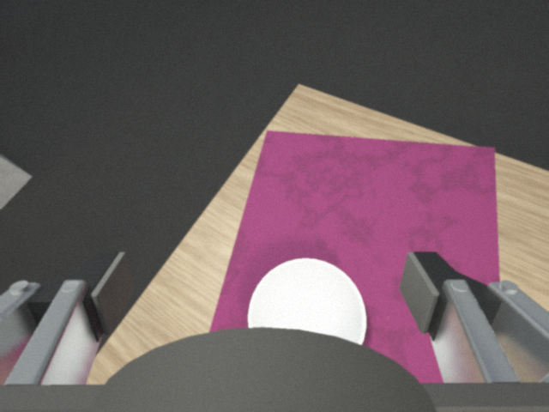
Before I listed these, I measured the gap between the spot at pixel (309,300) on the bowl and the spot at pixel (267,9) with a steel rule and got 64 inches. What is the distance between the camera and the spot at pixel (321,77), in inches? 53.1
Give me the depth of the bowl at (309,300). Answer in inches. 14.2
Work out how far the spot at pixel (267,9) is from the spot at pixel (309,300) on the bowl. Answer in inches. 64
